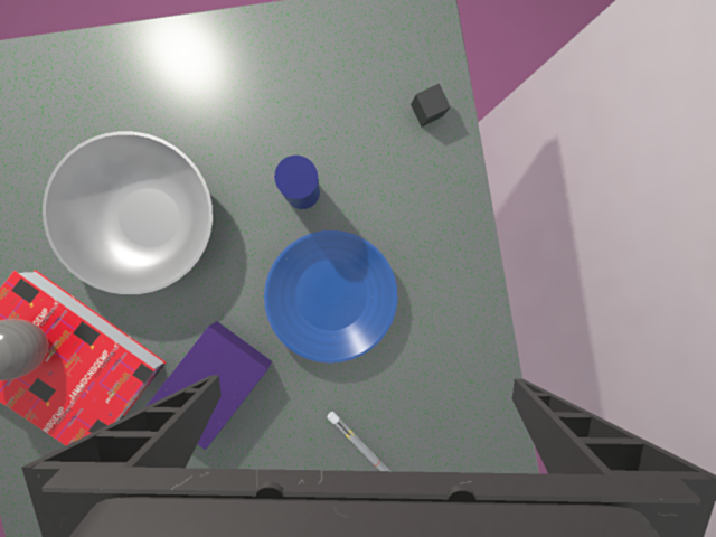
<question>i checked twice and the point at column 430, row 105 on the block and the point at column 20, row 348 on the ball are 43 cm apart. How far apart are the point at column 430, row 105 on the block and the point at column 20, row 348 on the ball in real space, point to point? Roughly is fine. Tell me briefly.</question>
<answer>43 cm</answer>
